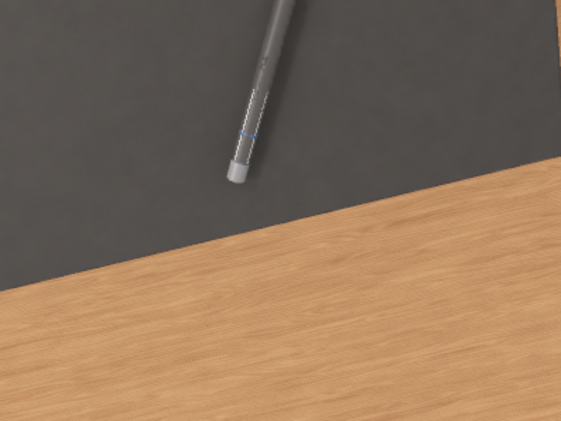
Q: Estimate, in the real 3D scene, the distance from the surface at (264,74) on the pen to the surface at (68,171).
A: 12cm
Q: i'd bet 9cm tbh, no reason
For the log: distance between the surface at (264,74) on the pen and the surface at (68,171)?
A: 12cm
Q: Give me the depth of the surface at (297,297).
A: 113cm
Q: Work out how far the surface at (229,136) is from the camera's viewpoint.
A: 38cm
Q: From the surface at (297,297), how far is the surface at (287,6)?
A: 82cm
